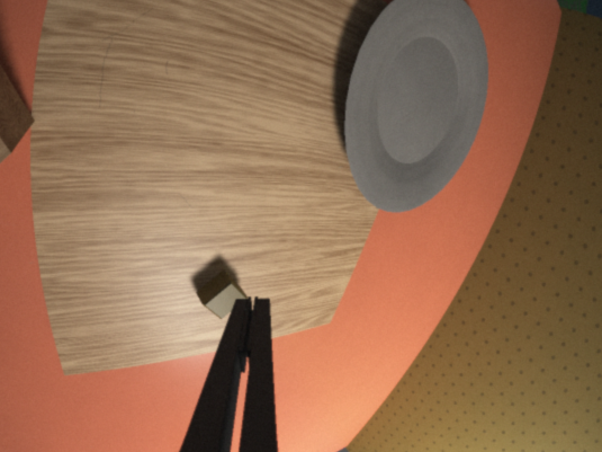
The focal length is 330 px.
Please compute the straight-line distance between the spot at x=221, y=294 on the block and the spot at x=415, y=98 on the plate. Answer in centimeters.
About 21.8cm
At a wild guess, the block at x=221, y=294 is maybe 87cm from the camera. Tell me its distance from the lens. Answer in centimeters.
About 21.8cm
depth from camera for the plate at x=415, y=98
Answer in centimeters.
About 25cm
